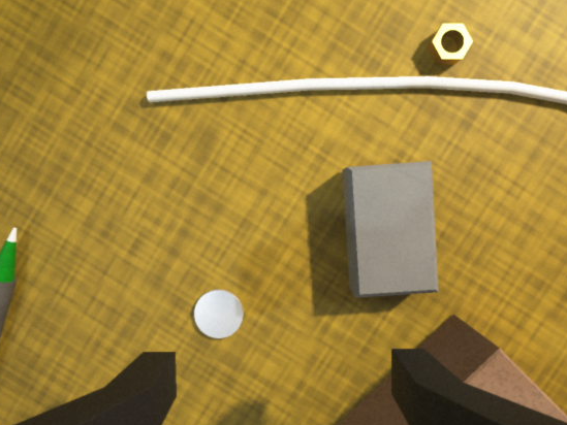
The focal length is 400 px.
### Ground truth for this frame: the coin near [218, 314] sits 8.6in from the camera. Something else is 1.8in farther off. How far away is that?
That comes to 10.4in.

